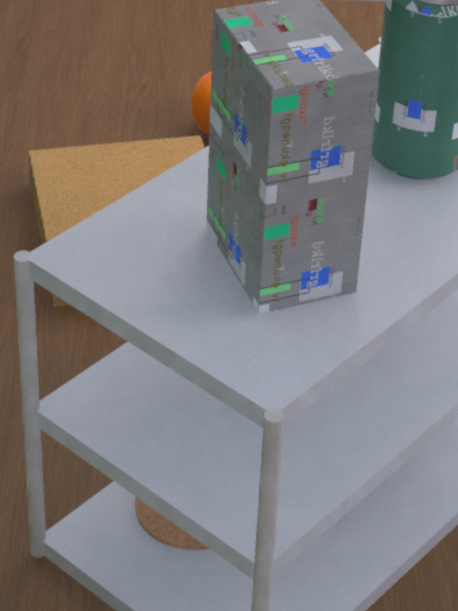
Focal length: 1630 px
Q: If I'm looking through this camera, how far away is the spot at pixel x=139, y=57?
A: 1792 mm
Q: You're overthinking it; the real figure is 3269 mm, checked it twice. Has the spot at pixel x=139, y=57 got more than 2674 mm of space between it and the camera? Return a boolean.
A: True
